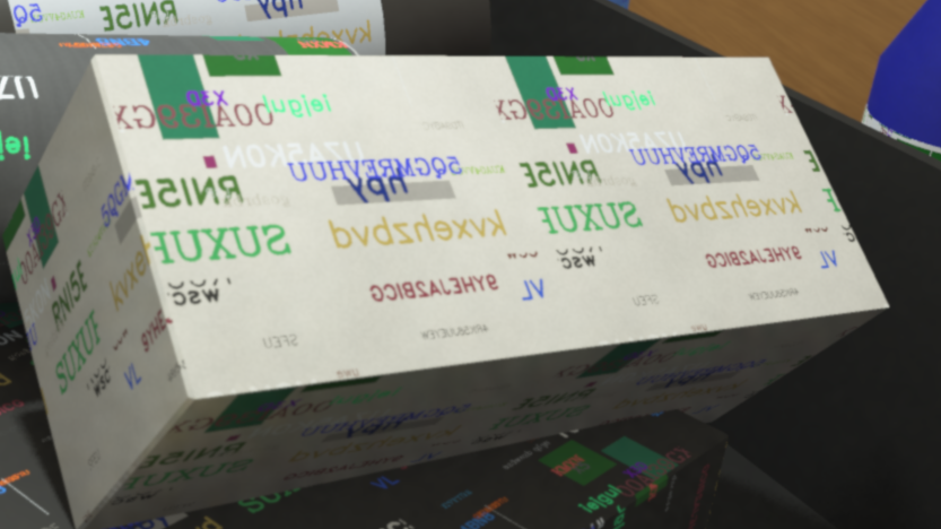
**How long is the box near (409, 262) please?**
Approximately 19.4 centimeters.

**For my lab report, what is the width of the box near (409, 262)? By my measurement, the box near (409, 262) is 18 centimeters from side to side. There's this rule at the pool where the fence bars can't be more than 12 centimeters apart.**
18 centimeters.

